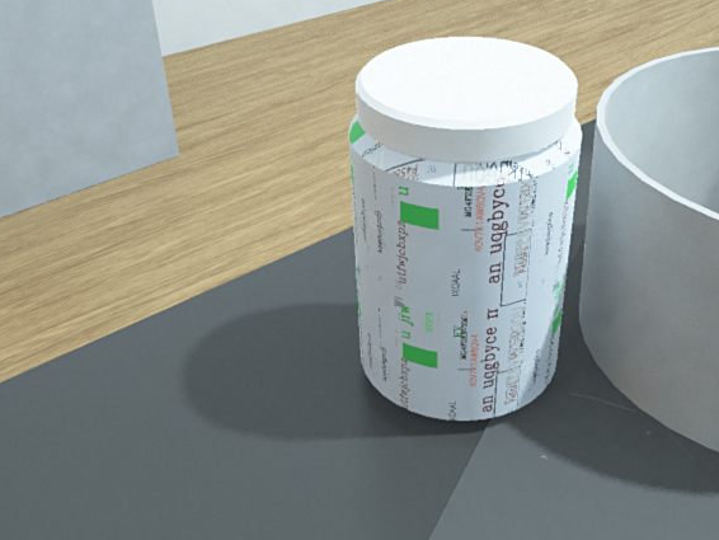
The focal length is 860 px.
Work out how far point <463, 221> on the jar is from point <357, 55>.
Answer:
about 254 centimetres
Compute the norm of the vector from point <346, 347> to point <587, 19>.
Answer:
about 279.7 centimetres
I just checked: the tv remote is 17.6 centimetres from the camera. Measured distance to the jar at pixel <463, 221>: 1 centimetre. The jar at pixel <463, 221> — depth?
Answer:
Roughly 27.4 centimetres. The 1 centimetre figure must have the wrong number or unit.
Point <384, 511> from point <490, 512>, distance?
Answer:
about 3.7 centimetres
